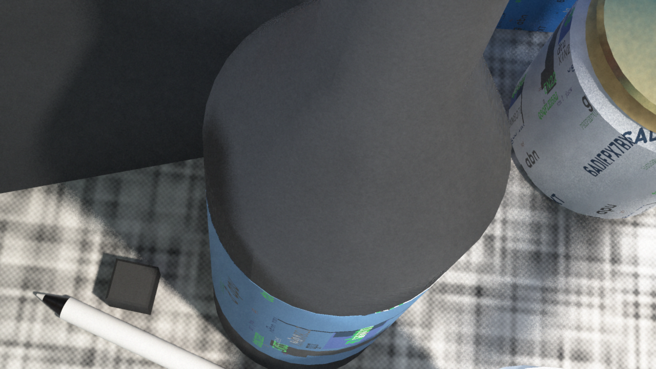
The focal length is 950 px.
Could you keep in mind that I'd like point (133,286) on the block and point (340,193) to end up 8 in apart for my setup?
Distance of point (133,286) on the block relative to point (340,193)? 8.2 in
